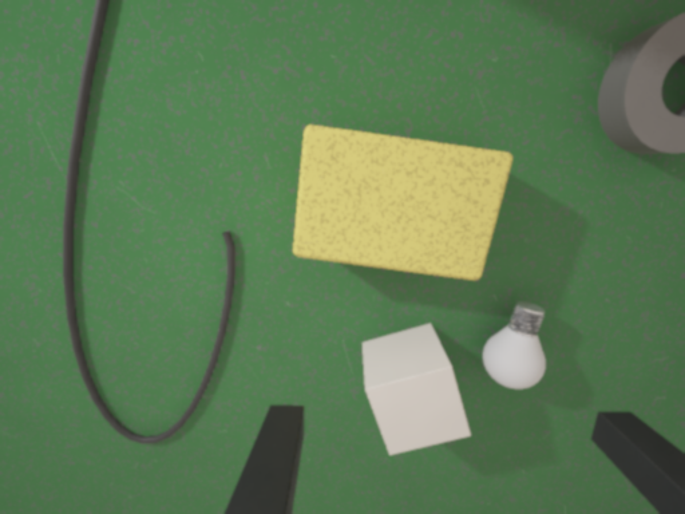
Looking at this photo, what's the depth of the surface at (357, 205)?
166 millimetres
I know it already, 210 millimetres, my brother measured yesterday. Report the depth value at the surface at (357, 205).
210 millimetres
